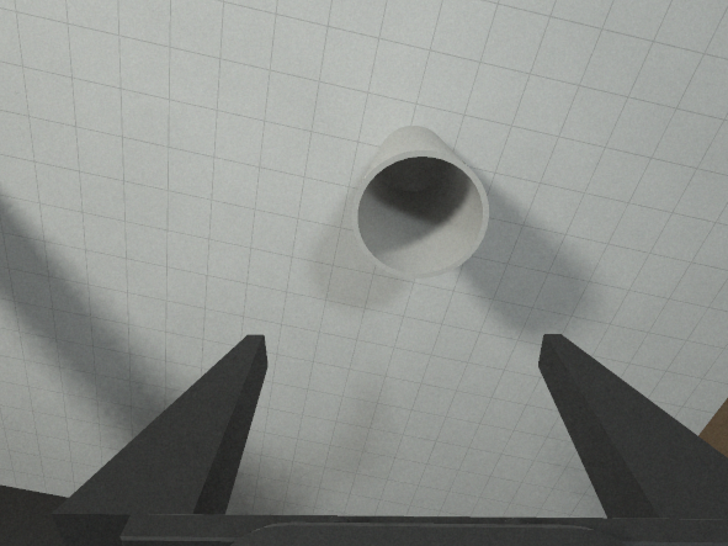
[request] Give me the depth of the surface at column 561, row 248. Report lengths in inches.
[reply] 14.4
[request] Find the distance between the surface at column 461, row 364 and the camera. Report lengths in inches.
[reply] 16.6
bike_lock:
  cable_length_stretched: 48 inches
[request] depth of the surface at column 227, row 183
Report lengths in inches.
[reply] 14
